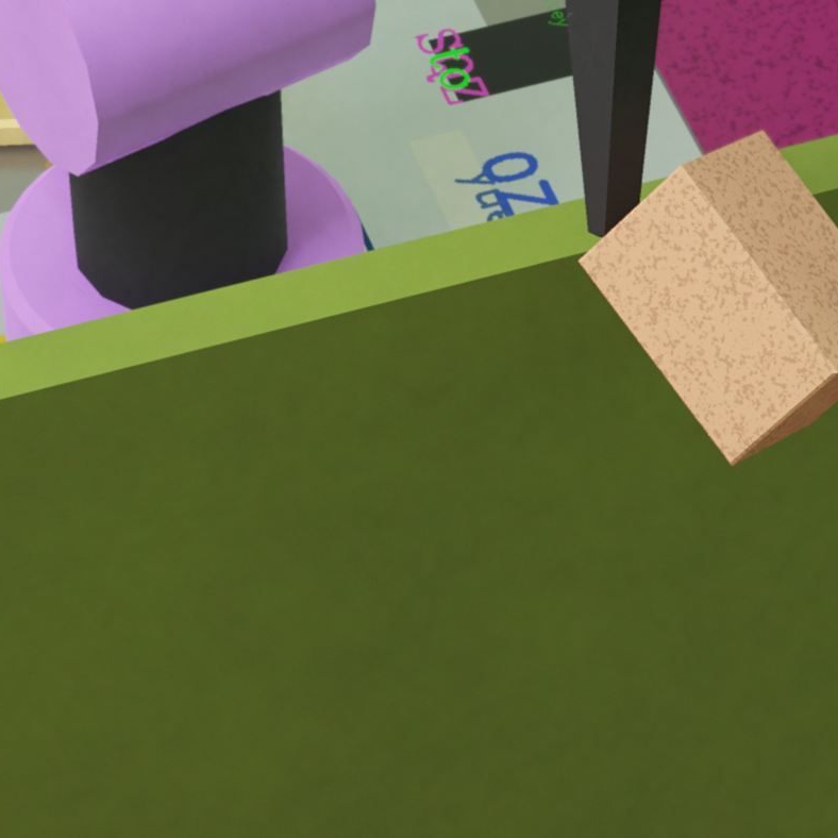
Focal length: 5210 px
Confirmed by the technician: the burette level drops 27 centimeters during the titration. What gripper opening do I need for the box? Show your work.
Depth ~ 133.6 cm
Opposite edges: (655, 363), (835, 226)
Apparent size = sqrt((835 - 655)**2 + (363 - 226)**2) = 226 px
Actual size = depth * apparent size / focal length = 133.6 * 226 / 5210 = 5.8 cm
